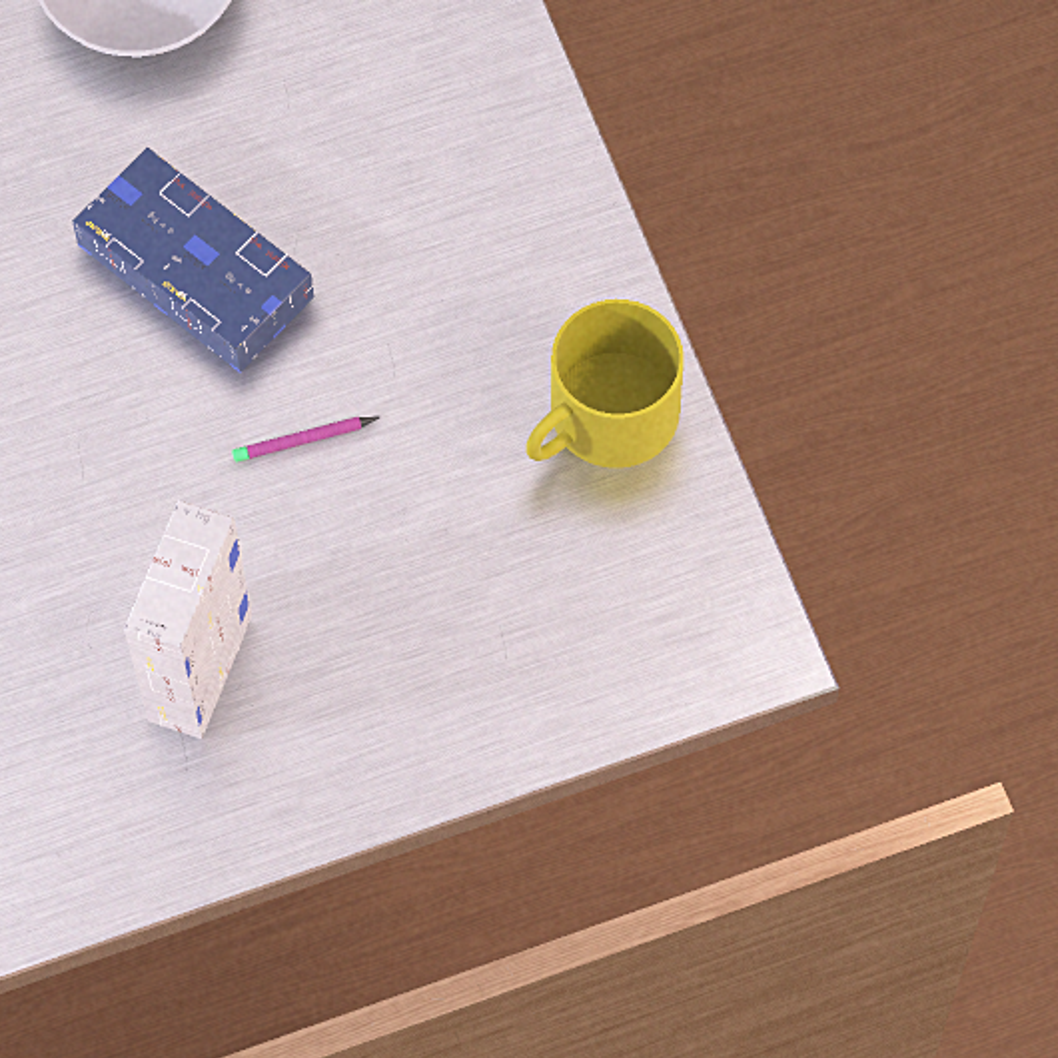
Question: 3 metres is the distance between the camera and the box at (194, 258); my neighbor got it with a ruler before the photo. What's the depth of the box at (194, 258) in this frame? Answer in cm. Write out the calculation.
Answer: Depth ≈ 300.0 cm (your figure)
There's nothing to calculate: the depth is 300.0 cm.
